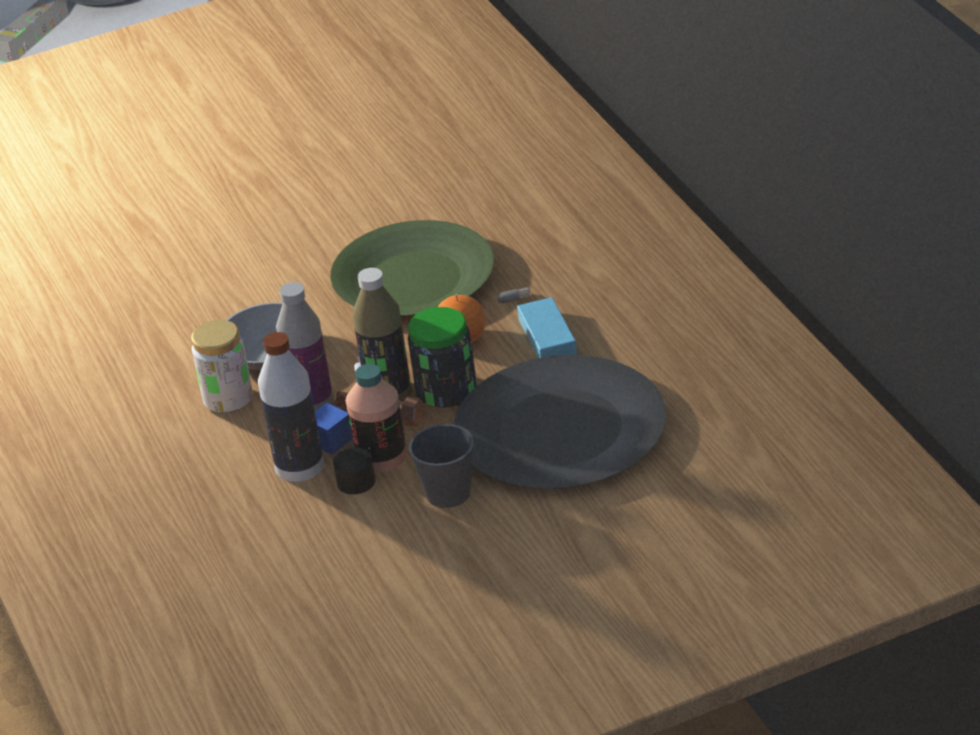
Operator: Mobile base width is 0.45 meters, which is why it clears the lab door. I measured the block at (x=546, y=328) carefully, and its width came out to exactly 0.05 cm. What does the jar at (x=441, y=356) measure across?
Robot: 0.08 meters
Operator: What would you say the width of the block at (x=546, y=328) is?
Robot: About 0.05 meters, going by the photo. Is 0.05 cm a typo?
